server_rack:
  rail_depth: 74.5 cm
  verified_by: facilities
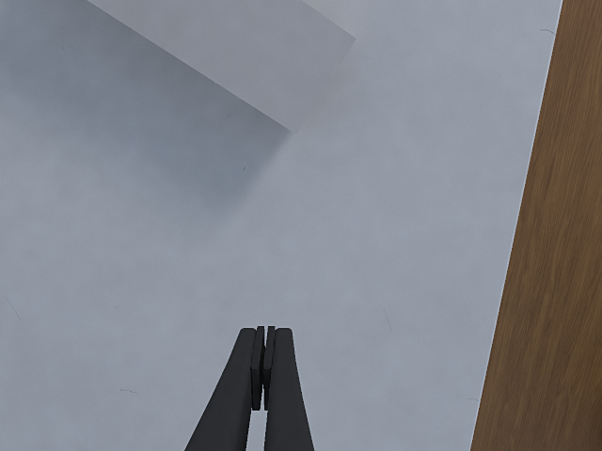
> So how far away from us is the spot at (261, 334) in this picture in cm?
Relative to the camera, the spot at (261, 334) sits at a depth of 13.3 cm.
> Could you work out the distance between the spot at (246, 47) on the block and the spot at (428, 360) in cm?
The vector from the spot at (246, 47) on the block to the spot at (428, 360) has a length of 18.3 cm.
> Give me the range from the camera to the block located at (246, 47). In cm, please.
Seen from the camera, the block located at (246, 47) lies at a depth of 16.8 cm.
